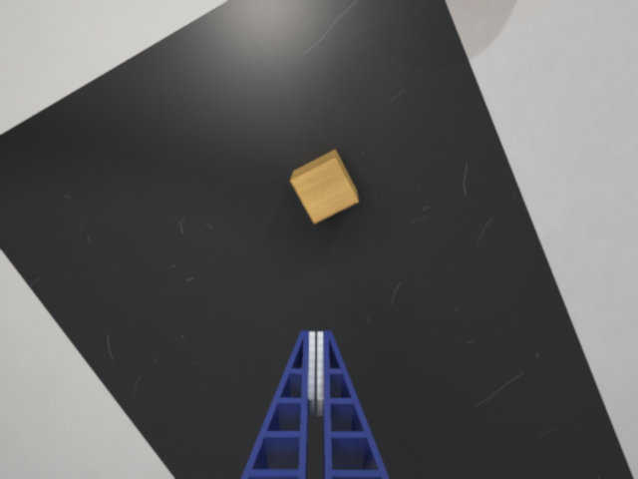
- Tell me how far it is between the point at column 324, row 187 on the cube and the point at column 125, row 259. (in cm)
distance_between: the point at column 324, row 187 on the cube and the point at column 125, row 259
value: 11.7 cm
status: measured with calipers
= 11.7
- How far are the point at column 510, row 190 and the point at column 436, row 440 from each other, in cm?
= 15.4
